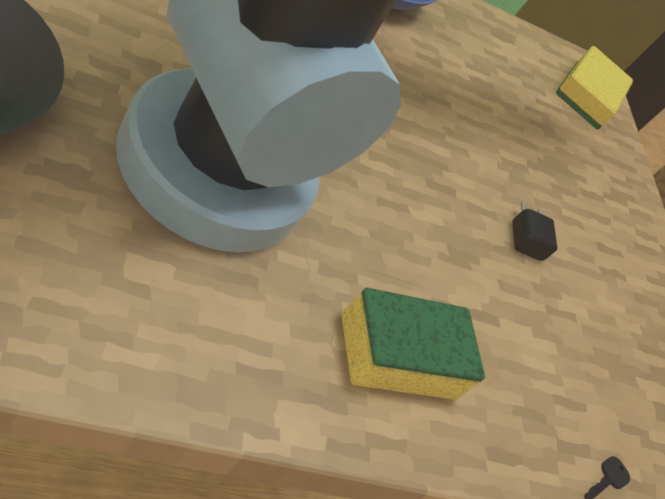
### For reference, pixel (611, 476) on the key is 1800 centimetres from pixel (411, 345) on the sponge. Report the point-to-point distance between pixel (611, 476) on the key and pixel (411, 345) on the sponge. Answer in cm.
About 20.1 centimetres, going by the photo. Is 1800 centimetres a typo?

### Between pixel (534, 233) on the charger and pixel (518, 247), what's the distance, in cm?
1.8 centimetres

